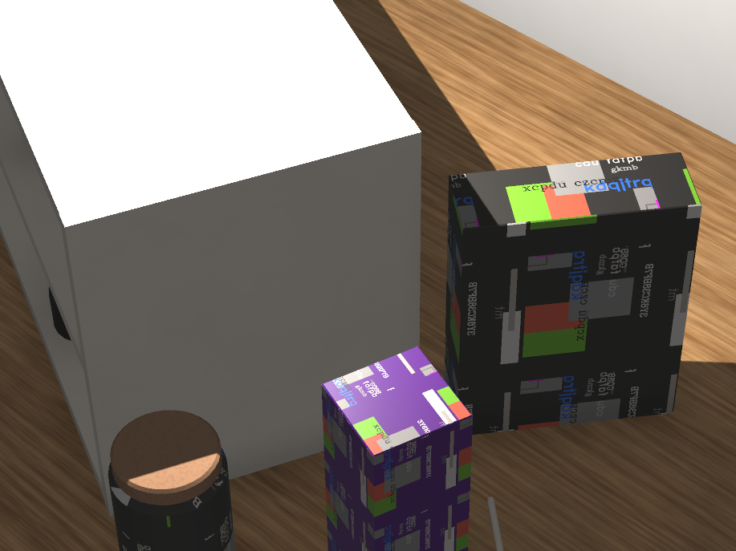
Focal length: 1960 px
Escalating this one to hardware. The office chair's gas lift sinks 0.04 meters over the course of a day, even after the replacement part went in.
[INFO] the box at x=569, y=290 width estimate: 0.17 meters
